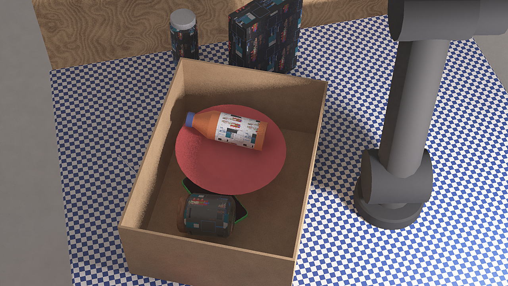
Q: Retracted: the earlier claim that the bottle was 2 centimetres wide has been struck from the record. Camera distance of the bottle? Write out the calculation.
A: Physical size: about 5.5 cm
Endpoints: (222, 141), (228, 114)
Apparent size = sqrt((228 - 222)^2 + (141 - 114)^2) = 28 px
Focal length: about 690 px
Distance = focal length * physical size / apparent size = 690 * 5.5 / 28 = 135.5 cm
